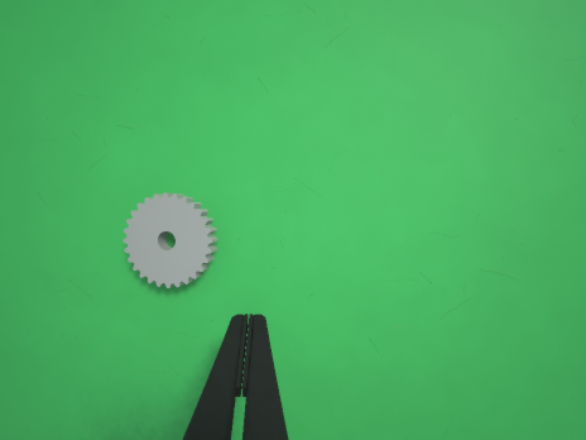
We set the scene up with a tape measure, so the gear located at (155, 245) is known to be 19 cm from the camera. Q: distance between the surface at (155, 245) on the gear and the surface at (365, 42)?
16.4 cm
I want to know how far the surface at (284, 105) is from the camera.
18.7 cm
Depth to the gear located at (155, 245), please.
19 cm
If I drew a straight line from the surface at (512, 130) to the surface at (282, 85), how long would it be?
12.4 cm
